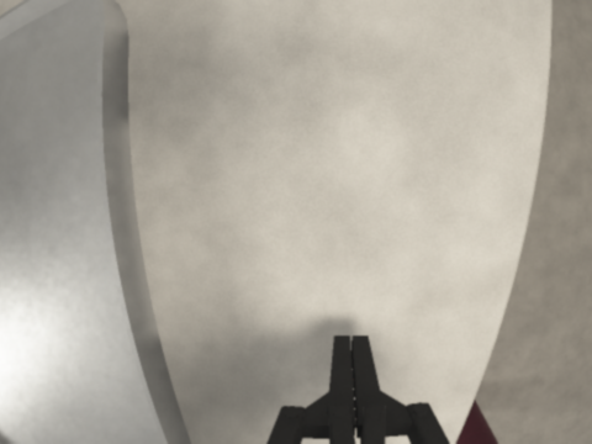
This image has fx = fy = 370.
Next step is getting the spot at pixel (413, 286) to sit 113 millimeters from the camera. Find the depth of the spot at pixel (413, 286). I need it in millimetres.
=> 147
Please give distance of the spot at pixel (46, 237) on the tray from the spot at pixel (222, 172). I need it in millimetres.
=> 111
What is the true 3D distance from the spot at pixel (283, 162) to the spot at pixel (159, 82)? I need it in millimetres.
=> 71
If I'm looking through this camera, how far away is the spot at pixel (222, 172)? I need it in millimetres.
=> 153
